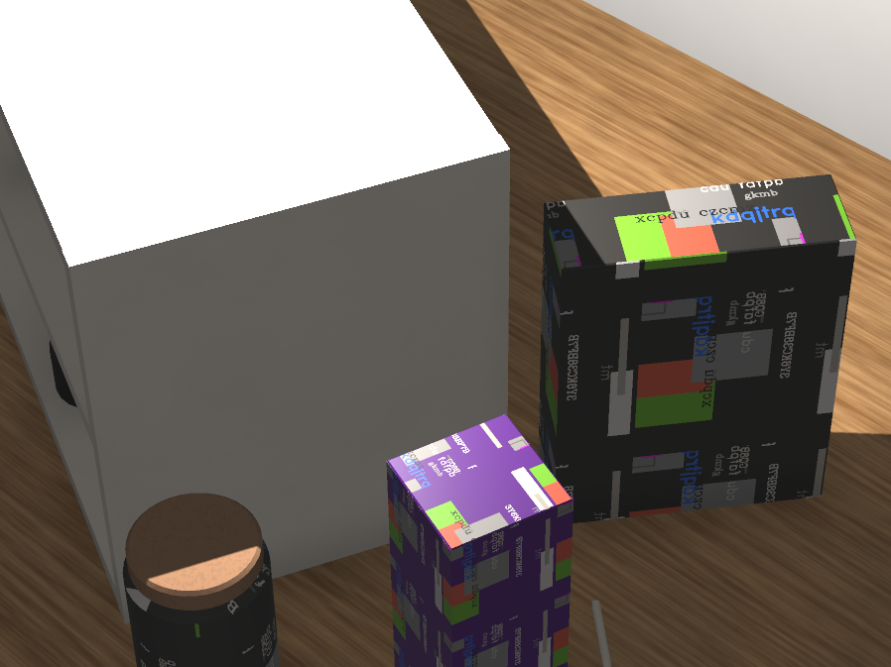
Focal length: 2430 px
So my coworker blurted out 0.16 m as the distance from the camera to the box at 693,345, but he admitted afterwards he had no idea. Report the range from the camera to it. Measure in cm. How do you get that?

Real span ≈ 17.3 cm
Edge pixels: (541, 364), (844, 334)
Span in the image = √((844 − 541)² + (364 − 334)²) = 304 px
Depth = focal length × real span / span in the image = 2430 × 17.3 / 304 = 138.3 cm
